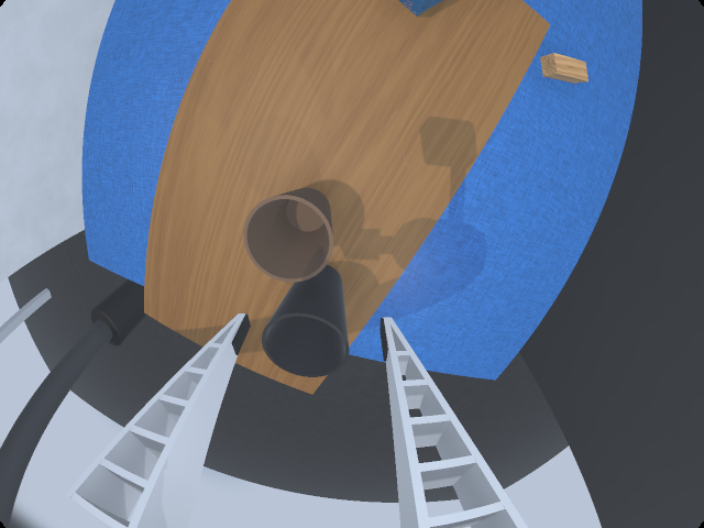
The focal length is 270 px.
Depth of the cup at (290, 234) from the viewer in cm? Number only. 26.7
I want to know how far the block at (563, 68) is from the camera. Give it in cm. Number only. 16.7
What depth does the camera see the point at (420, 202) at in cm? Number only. 27
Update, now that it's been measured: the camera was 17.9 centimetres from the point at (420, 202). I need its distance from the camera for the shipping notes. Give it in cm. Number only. 17.9
